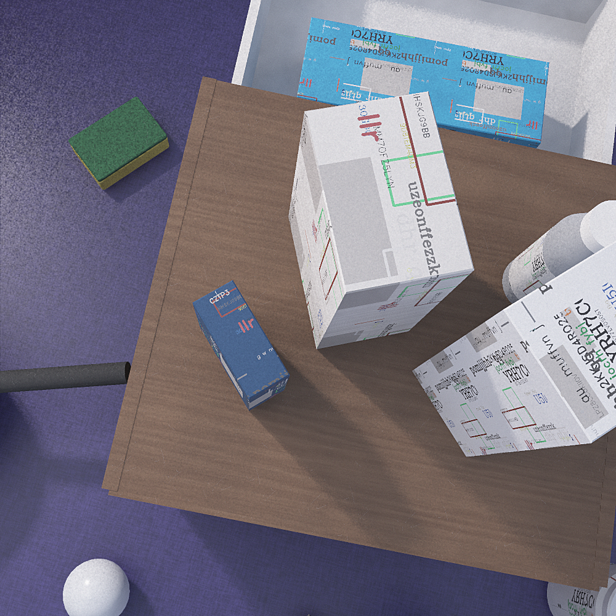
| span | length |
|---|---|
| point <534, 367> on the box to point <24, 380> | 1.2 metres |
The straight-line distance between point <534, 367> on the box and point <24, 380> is 1.2 metres.
